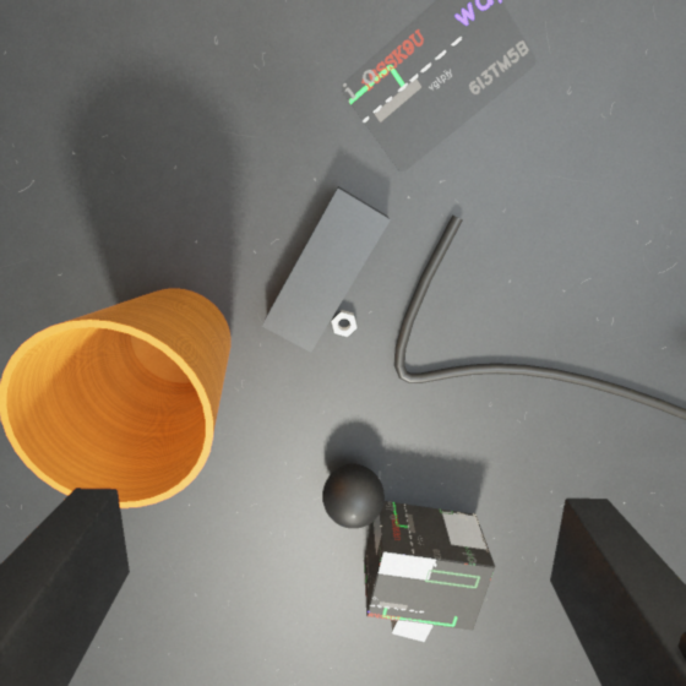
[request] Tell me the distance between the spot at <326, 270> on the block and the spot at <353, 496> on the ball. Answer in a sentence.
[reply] I get 136 millimetres.
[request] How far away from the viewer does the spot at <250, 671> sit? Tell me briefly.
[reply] About 410 millimetres.
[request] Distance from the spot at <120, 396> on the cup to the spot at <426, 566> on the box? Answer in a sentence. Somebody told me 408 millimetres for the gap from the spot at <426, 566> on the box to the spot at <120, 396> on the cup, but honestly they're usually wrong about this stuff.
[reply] They're about 205 millimetres apart.
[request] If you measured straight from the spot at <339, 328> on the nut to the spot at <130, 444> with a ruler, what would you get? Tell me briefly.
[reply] roughly 130 millimetres
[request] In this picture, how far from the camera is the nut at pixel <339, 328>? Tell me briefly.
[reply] Close to 305 millimetres.
